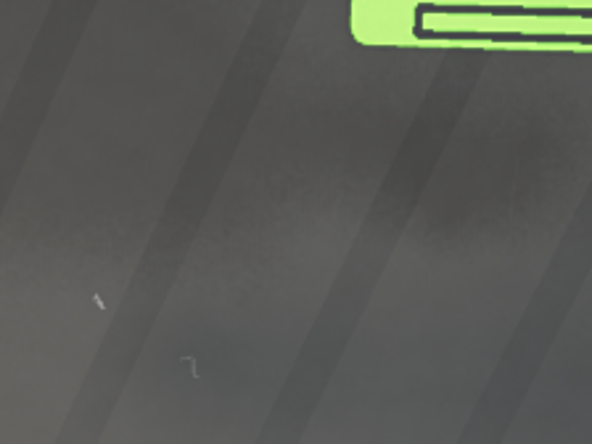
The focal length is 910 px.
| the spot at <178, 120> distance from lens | 15.6 cm |
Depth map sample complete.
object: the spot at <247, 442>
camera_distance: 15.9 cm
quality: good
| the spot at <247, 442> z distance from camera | 15.9 cm |
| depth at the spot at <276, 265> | 15.7 cm |
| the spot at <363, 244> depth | 15.9 cm |
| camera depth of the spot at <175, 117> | 15.4 cm |
